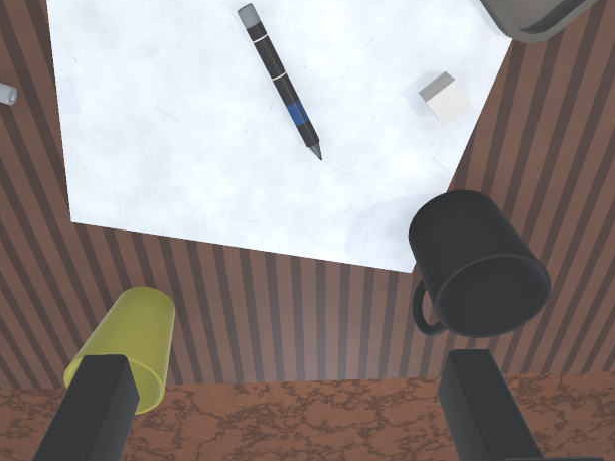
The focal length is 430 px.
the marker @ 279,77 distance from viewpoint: 333 millimetres
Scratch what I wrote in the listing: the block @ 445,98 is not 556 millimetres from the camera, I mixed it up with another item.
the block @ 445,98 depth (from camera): 332 millimetres
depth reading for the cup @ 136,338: 400 millimetres
